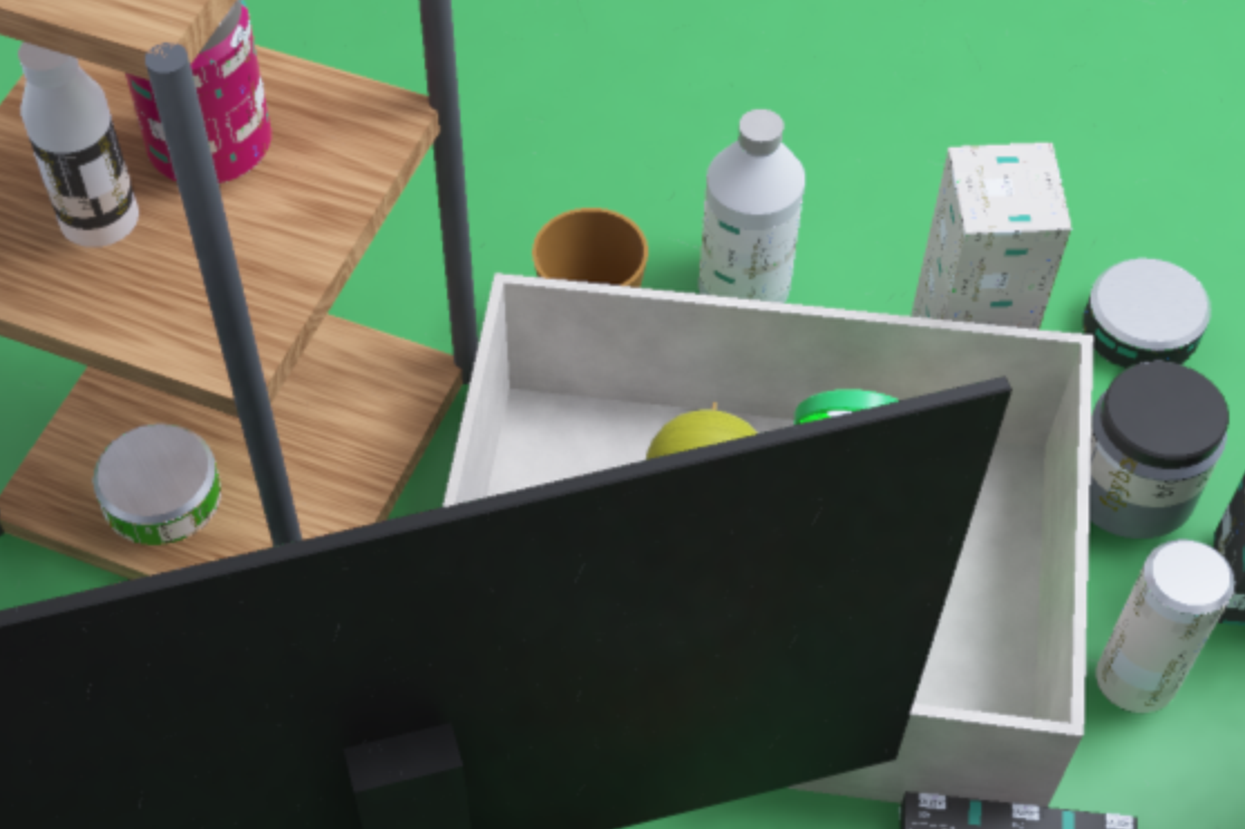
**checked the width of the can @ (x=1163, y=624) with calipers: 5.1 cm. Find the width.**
5.1 cm.

